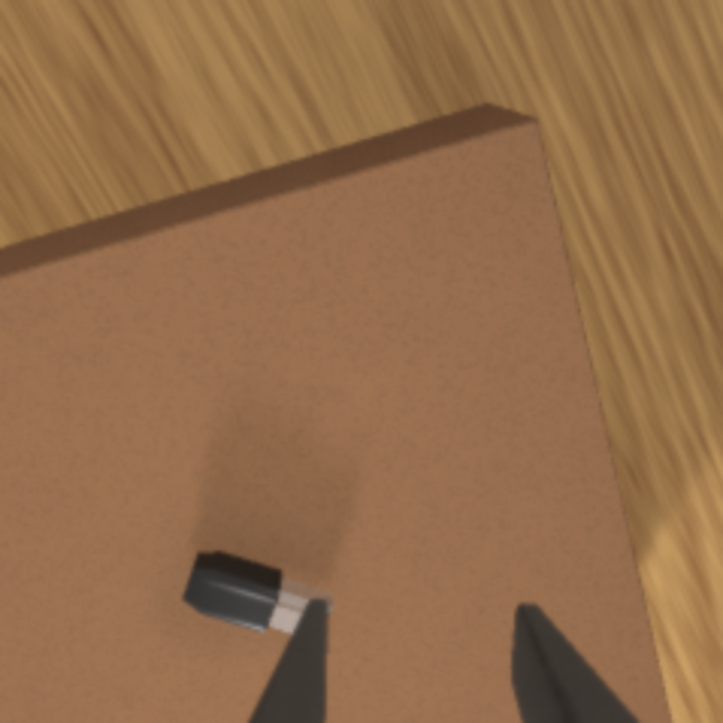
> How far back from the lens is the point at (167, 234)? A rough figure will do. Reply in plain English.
Along the camera's viewing axis, the point at (167, 234) is 22 cm out.
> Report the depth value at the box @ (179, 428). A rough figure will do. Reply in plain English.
The box @ (179, 428) has a depth from the camera of 24 cm.
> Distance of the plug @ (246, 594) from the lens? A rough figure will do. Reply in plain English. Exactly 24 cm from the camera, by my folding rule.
The z-distance from the camera to the plug @ (246, 594) is 24 cm.
